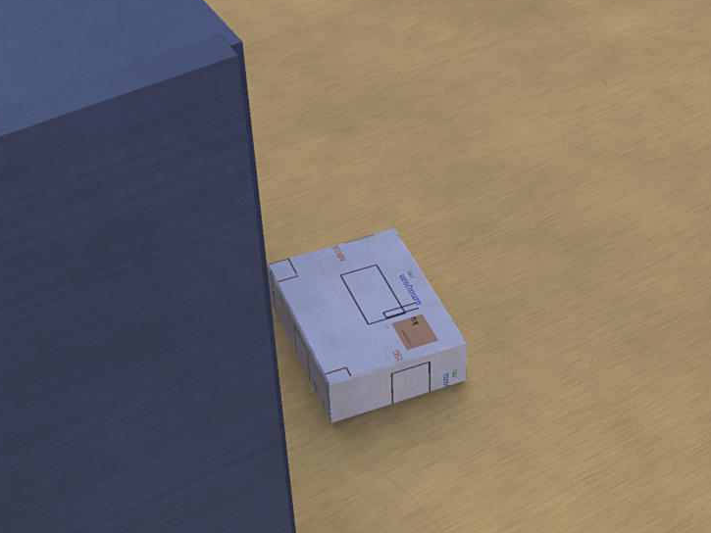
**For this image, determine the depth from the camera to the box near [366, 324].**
534 mm

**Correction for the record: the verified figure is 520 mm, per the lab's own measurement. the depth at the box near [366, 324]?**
520 mm

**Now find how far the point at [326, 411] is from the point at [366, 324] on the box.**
35 mm

